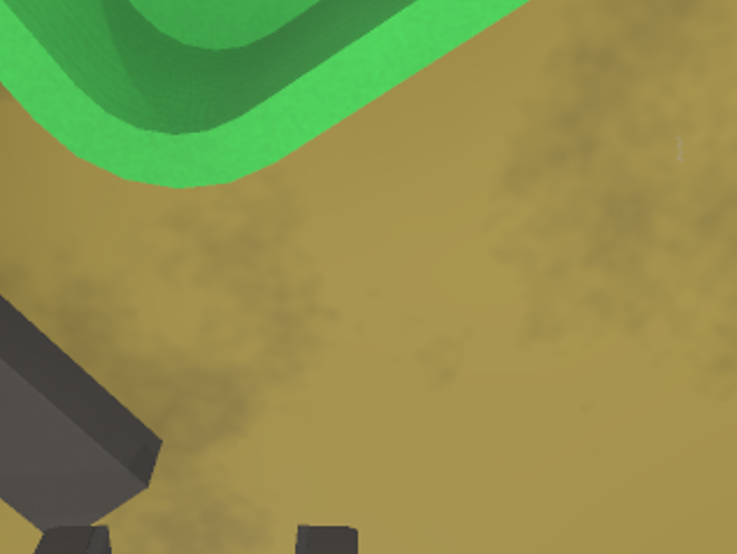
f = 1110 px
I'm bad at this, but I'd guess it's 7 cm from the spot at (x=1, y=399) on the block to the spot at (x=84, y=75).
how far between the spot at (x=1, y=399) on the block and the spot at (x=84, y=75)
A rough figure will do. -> 6 cm
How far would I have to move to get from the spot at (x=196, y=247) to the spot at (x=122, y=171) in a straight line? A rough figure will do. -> 4 cm
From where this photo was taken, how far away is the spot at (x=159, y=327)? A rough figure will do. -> 17 cm
